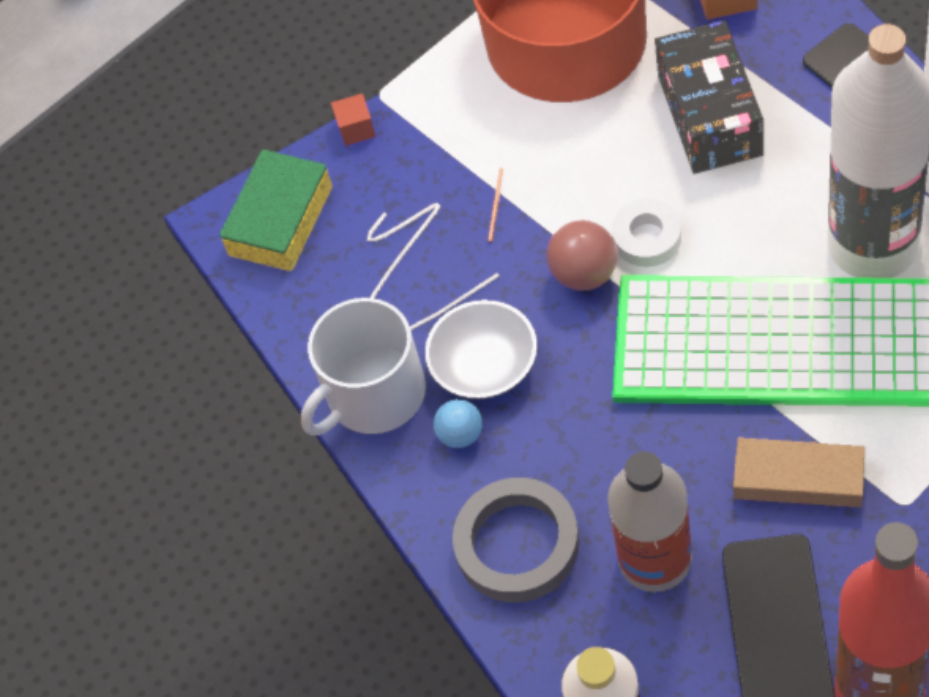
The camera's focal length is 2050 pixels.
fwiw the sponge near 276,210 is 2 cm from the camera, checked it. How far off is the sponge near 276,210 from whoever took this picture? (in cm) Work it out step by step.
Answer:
2 cm can't be right, so I'll go by the picture.
Physical size: about 11.0 cm
Edge pixels: (251, 261), (302, 159)
Size in the image = sqrt((302 - 251)^2 + (261 - 159)^2) = 114 px
Distance from the camera = focal length * physical size / size in the image = 2050 * 11.0 / 114 = 197.8 cm
